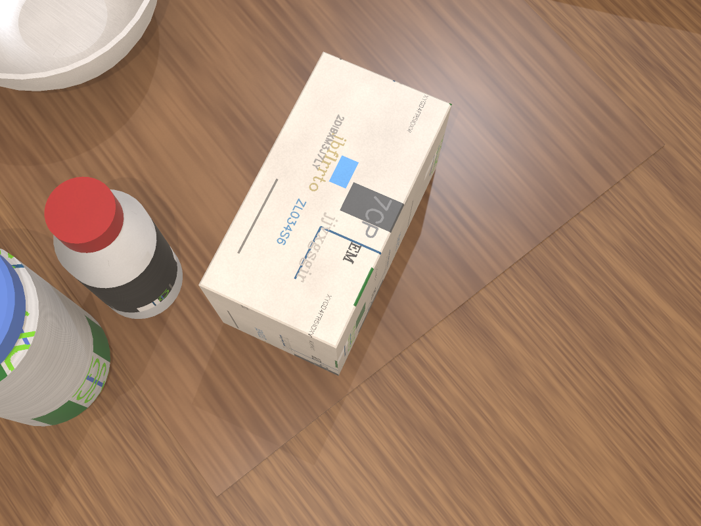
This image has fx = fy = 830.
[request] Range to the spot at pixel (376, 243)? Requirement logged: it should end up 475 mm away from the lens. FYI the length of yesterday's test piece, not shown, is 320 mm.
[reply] 373 mm, roughly.
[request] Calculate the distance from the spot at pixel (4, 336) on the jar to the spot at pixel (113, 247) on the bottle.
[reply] 66 mm or so.
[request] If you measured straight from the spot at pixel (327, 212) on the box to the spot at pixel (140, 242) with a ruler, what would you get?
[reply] It comes to 85 mm.
